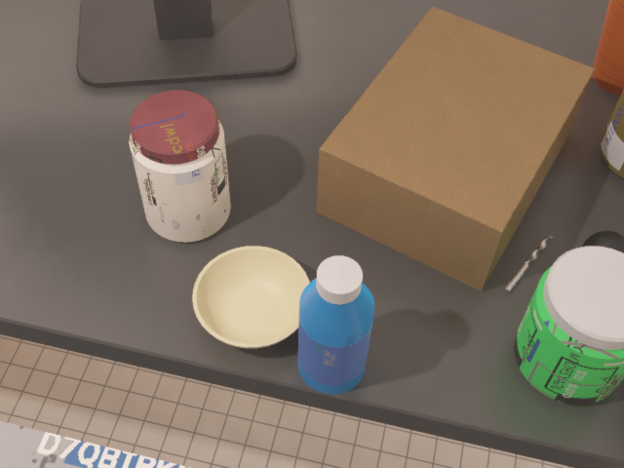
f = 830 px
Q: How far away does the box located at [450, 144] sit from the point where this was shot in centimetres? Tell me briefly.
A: Close to 66.8 centimetres.
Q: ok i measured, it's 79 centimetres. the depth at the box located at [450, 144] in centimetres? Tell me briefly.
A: 79 centimetres.
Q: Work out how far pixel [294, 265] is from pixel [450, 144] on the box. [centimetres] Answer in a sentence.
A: I get 18.8 centimetres.
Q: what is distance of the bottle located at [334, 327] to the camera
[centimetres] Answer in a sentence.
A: The depth is 65.6 centimetres.
